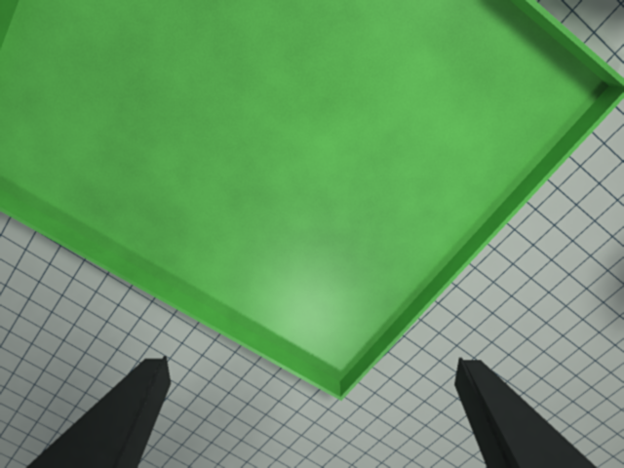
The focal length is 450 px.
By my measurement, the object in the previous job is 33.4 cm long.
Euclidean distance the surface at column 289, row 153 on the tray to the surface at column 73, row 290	17.3 cm
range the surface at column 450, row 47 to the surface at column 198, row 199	16.3 cm
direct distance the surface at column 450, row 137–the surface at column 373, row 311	12 cm
